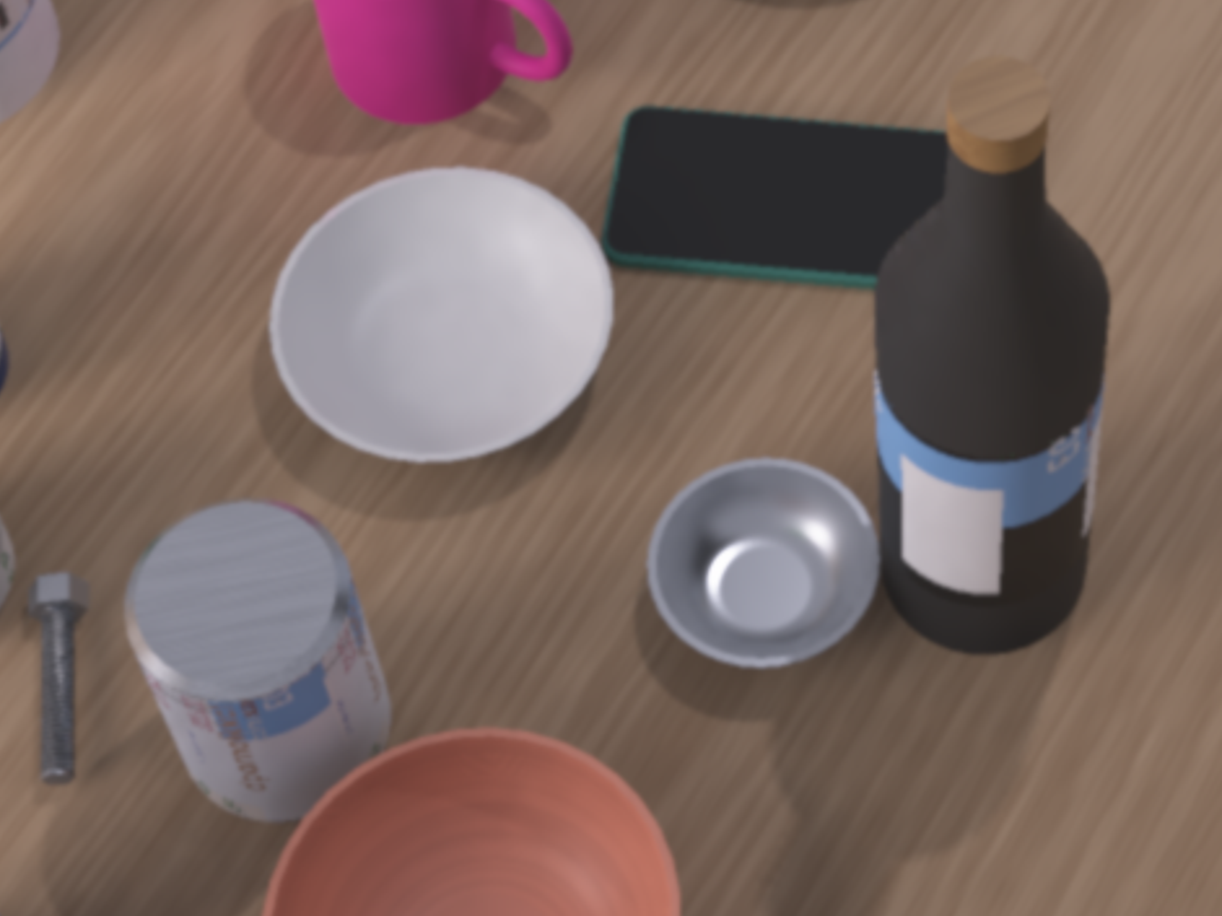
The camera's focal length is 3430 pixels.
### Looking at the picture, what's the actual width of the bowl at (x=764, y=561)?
around 3.2 inches

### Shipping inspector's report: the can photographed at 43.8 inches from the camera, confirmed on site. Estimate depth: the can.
43.8 inches

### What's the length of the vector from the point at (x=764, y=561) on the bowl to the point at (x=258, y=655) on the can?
around 8.2 inches

